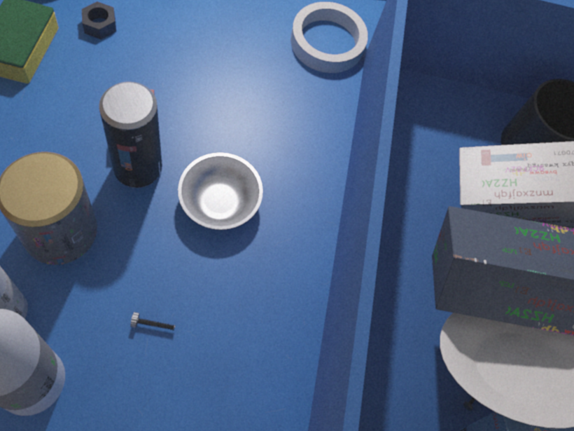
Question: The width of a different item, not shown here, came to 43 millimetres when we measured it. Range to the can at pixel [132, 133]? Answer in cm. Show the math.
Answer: Physical size: about 5.1 cm
Opposite edges: (105, 138), (159, 131)
Size in pixels = sqrt((159 - 105)^2 + (138 - 131)^2) = 54 px
Focal length: about 630 px
Distance = focal length * physical size / size in pixels = 630 * 5.1 / 54 = 59.5 cm
